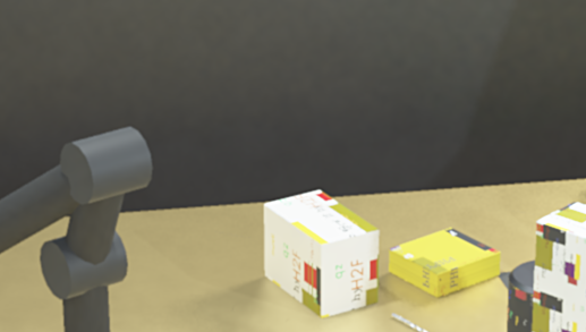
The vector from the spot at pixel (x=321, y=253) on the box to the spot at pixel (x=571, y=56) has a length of 0.63 meters.
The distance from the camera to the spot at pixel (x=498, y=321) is 2.26 meters.
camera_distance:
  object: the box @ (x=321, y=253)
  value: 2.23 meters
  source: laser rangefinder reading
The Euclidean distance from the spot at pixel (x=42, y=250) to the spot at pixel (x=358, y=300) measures 0.38 meters.
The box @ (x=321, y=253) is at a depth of 2.23 meters.
